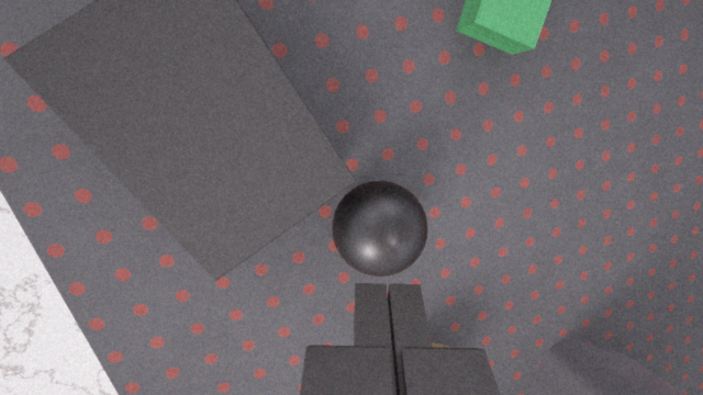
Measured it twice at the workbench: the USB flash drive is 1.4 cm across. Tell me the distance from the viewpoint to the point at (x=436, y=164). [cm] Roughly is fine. about 17 cm
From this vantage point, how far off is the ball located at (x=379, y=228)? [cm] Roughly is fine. about 13 cm
